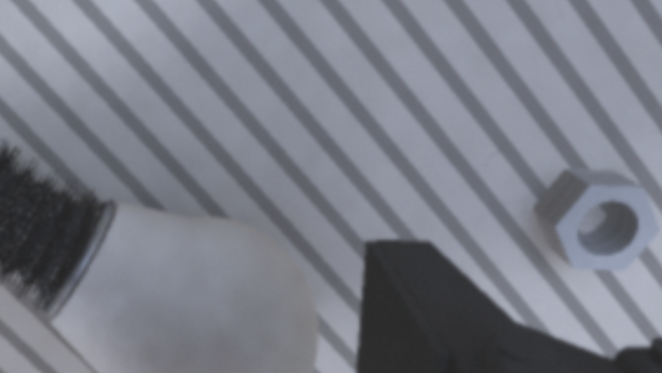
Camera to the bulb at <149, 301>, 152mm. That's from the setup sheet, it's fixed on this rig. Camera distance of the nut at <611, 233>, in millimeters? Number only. 222
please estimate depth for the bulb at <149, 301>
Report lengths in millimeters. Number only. 152
